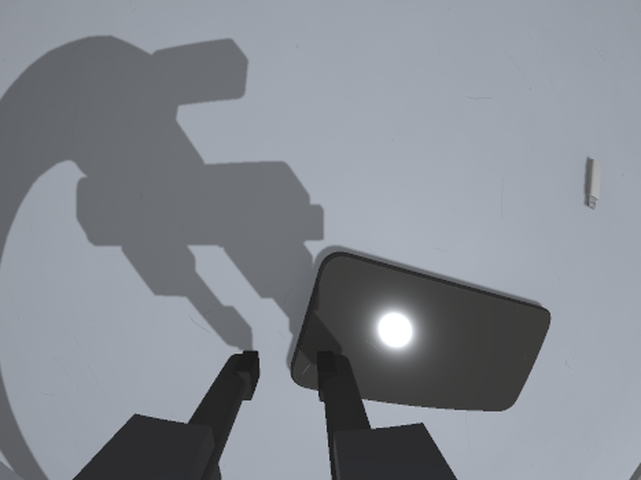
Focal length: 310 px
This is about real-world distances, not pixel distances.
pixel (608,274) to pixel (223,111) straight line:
27.5cm
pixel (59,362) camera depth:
13.9cm
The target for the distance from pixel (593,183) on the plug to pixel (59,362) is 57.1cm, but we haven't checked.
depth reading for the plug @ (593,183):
14cm
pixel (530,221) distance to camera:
14.6cm
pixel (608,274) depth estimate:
15.3cm
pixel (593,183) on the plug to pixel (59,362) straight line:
37.1cm
